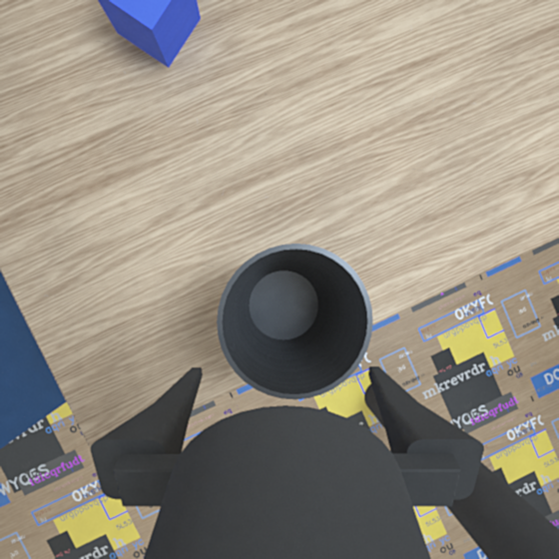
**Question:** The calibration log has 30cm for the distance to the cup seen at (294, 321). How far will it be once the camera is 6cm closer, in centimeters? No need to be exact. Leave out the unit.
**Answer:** 24

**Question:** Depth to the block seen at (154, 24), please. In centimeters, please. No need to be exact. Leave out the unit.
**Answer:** 24

